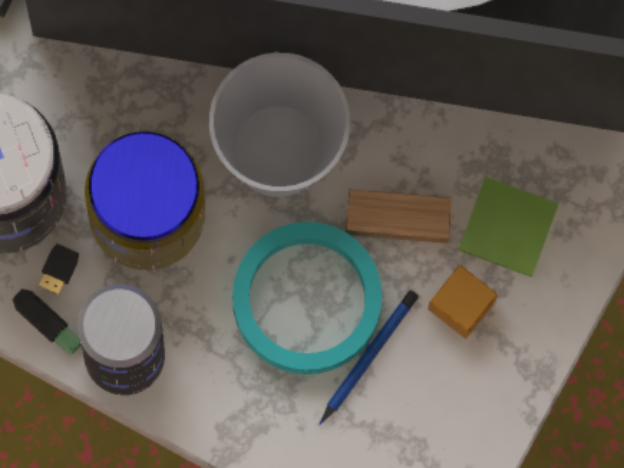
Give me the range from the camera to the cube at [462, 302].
~2.89 m
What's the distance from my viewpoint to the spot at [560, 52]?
~2.74 m
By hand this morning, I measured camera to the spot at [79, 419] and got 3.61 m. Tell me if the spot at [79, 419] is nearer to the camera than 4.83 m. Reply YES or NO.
YES
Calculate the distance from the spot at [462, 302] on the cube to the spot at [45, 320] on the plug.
~0.27 m
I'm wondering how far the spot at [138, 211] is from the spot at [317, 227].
~0.14 m
